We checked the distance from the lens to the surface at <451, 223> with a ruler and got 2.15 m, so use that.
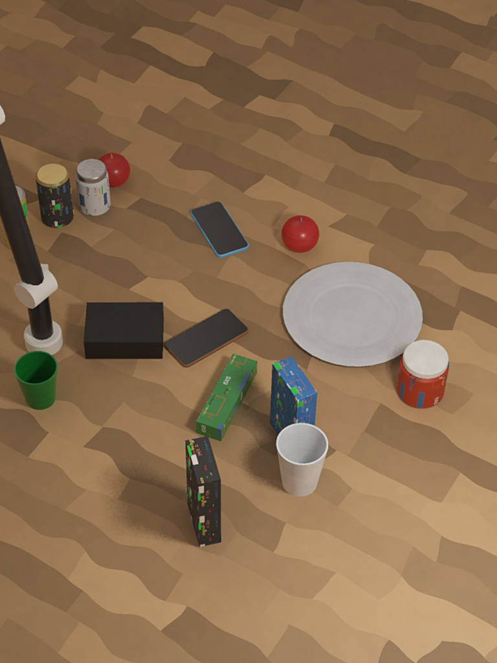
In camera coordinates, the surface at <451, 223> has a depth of 2.15 m.
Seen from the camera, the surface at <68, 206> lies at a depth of 2.11 m.
